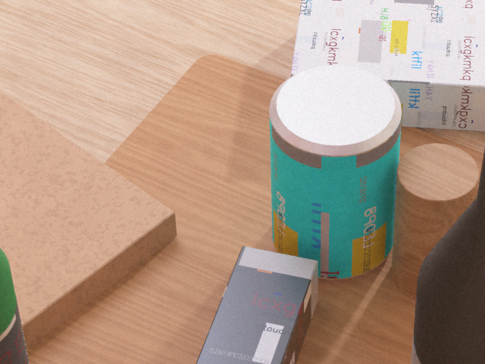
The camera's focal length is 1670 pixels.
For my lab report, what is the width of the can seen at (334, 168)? 7.1 centimetres.
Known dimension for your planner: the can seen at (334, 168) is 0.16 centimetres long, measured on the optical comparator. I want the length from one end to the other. 0.16 centimetres can't be right. It looks like about 12.6 centimetres.
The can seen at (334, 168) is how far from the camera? 91.6 centimetres.
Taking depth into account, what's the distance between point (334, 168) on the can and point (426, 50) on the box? 18.4 centimetres.
